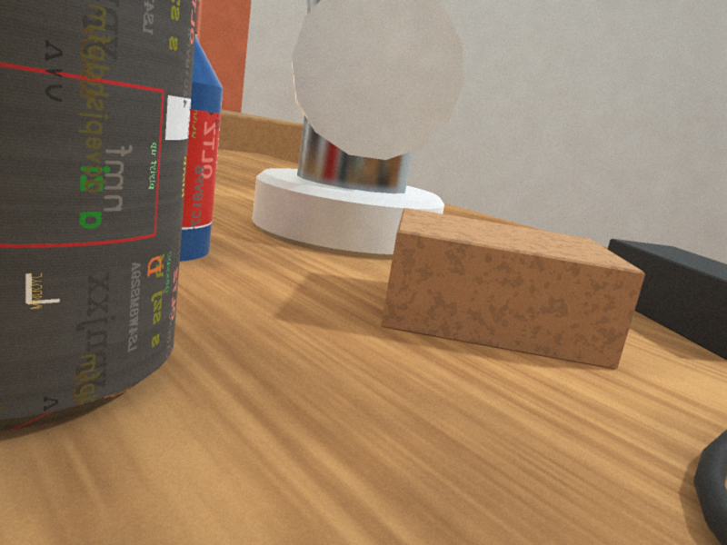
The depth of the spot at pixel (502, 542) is 104 mm.
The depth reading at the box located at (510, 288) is 198 mm.
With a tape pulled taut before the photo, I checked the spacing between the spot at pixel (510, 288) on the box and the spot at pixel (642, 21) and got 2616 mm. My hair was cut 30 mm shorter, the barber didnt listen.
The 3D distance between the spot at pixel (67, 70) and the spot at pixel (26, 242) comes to 32 mm.
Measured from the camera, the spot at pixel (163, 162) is 121 mm away.
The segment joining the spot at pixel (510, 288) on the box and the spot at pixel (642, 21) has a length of 2616 mm.
